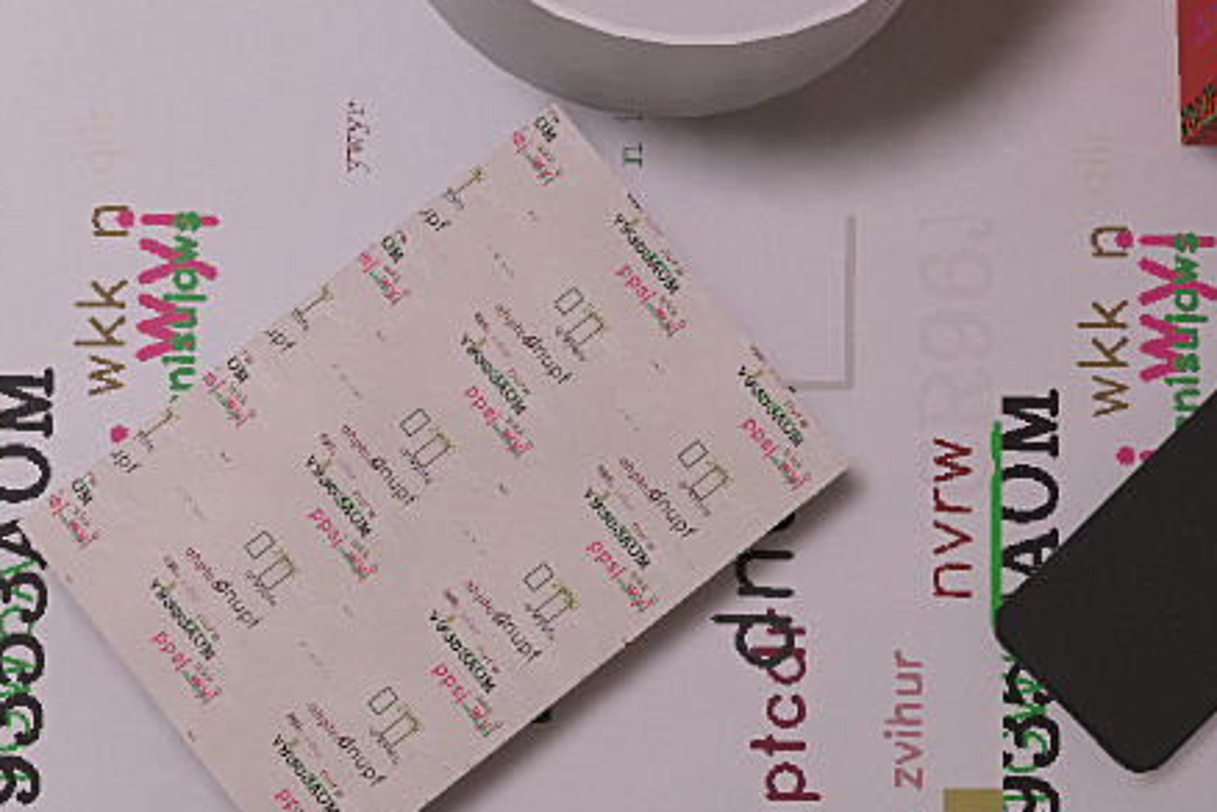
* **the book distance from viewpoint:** 44 inches
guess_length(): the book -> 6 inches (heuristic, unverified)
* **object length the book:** 8 inches
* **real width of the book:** 6 inches
